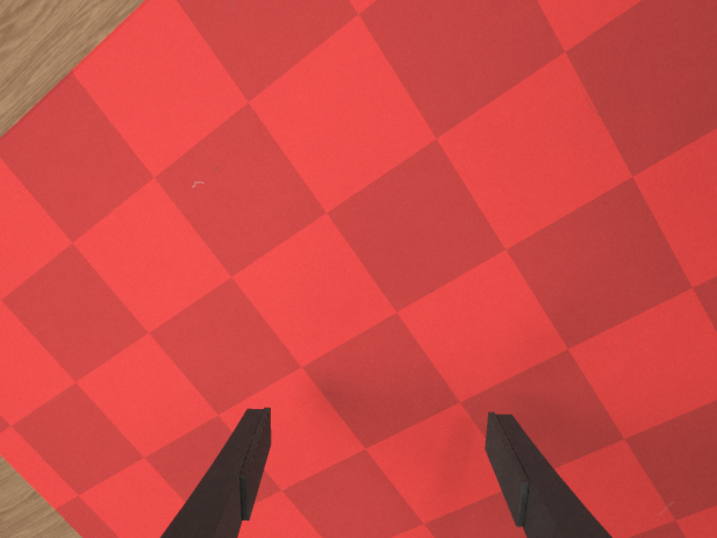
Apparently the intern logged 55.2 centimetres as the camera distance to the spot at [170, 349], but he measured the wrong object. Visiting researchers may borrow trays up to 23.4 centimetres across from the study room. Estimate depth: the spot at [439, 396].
19.6 centimetres
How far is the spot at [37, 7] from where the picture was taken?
97.8 centimetres
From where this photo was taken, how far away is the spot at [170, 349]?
20.3 centimetres
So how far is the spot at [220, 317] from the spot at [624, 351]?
15.5 centimetres
